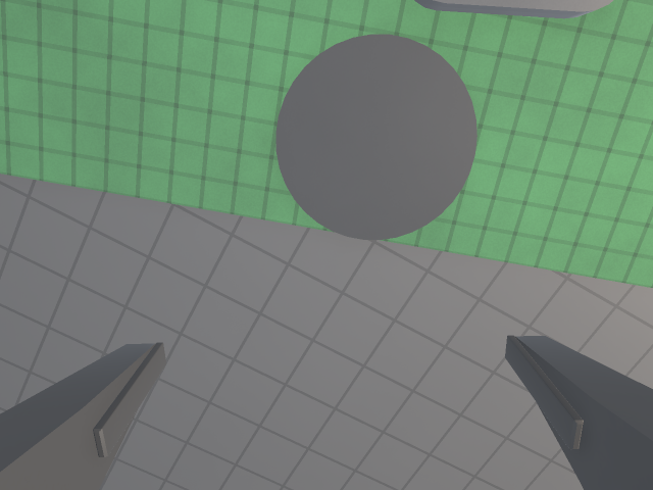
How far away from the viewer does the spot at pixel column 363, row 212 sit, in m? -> 0.215 m
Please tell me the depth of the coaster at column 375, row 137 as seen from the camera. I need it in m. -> 0.204 m
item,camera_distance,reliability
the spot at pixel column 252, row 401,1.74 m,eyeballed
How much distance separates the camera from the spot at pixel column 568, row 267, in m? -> 0.226 m
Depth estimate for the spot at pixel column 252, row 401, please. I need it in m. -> 0.255 m
